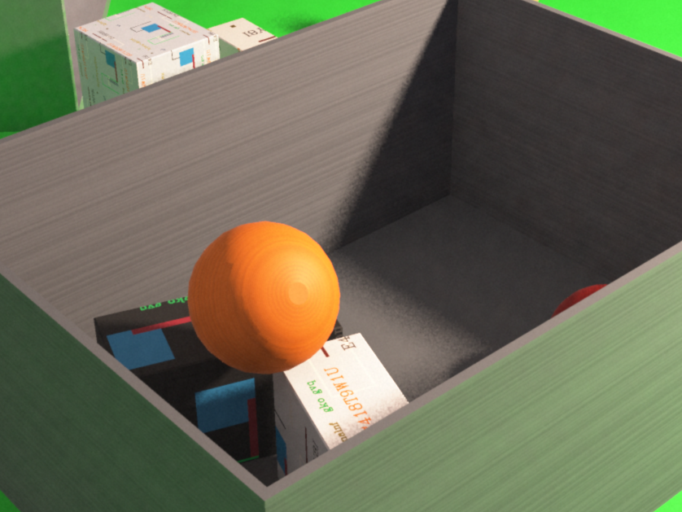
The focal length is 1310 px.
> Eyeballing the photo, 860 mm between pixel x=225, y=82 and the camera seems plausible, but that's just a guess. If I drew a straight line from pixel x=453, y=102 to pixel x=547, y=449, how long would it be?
Approx. 381 mm
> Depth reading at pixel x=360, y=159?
Approx. 870 mm
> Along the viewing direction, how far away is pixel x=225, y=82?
Approx. 763 mm
